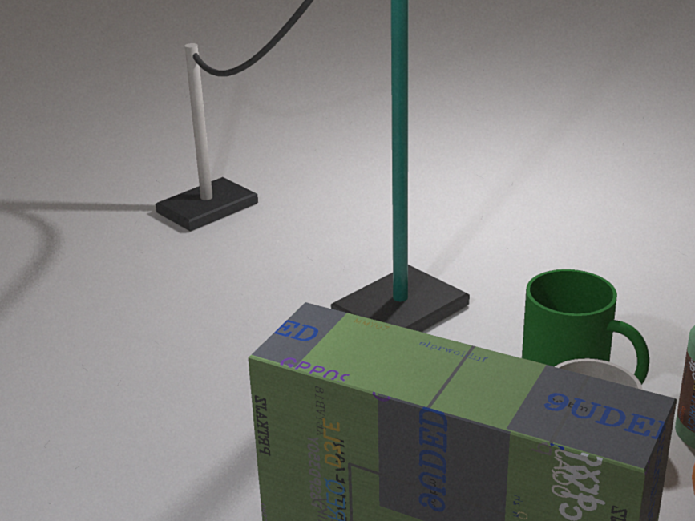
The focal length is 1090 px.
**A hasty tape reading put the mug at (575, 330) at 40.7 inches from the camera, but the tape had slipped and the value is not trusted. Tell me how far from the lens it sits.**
approximately 34.2 inches

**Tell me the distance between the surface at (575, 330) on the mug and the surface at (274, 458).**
approximately 15.6 inches

